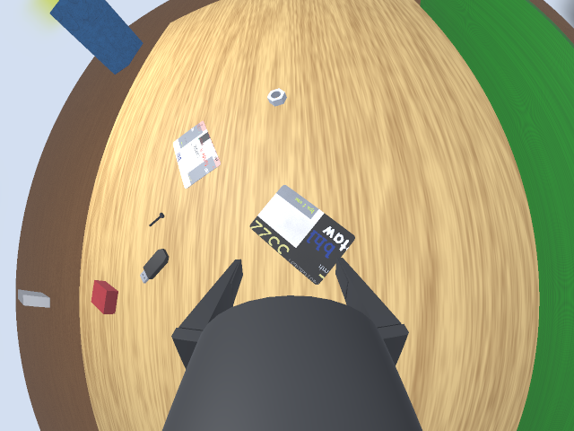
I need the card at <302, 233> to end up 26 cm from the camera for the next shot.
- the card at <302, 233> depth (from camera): 21 cm
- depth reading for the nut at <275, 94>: 26 cm
